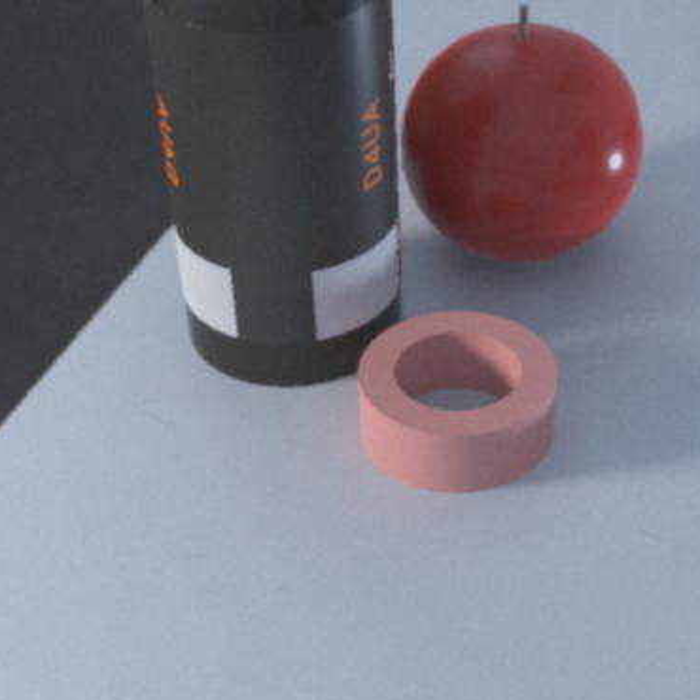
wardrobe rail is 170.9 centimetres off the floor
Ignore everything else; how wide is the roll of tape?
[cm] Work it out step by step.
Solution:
Distance from the camera ≈ 41.5 cm
Endpoints: (360, 402), (555, 402)
Size in pixels = 555 - 360 = 195 px
Focal length ≈ 1680 px
Real size = distance from the camera · size in pixels / focal length = 41.5 · 195 / 1680 = 4.8 cm
